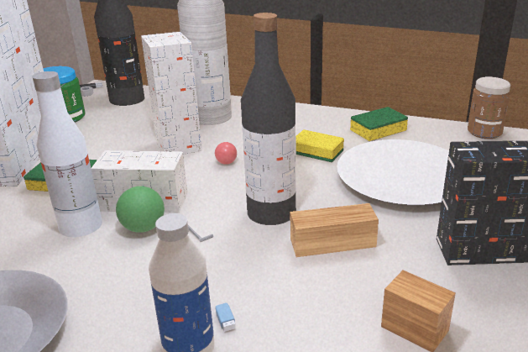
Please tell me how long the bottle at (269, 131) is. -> Around 12 inches.
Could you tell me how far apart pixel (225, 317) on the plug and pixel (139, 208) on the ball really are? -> Around 8.8 inches.
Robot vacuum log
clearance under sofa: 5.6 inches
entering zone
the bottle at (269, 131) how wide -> Around 2.9 inches.
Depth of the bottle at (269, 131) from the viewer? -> Around 29.9 inches.
